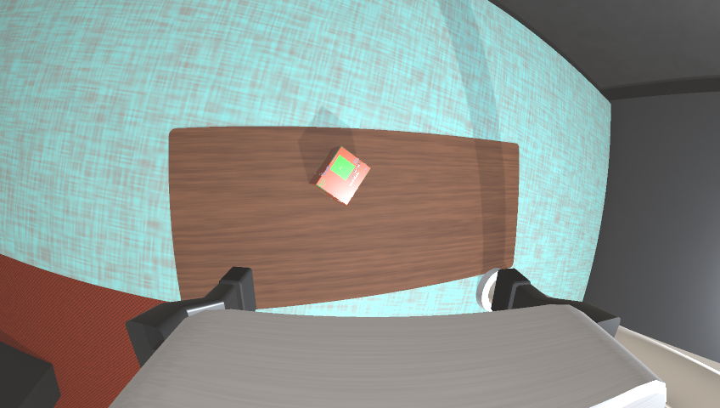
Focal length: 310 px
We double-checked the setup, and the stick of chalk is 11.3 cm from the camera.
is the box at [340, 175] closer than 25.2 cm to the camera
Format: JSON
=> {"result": false}
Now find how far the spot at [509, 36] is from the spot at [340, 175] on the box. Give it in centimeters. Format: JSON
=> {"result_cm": 50.2}
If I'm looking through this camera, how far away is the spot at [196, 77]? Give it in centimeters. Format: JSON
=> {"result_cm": 35.5}
